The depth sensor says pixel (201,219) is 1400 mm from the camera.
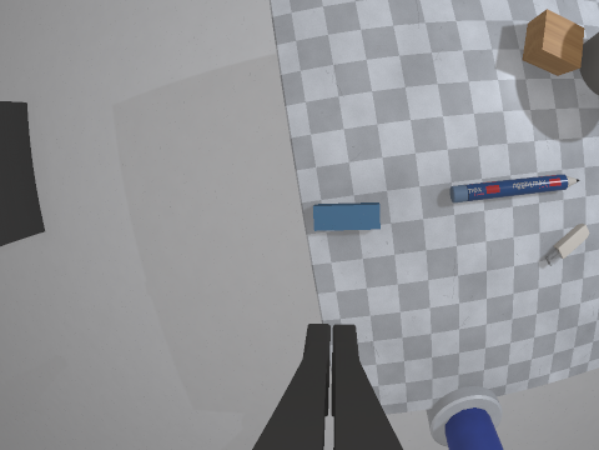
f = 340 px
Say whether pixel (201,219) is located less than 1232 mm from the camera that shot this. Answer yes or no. No
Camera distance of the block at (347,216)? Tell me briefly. 408 mm.
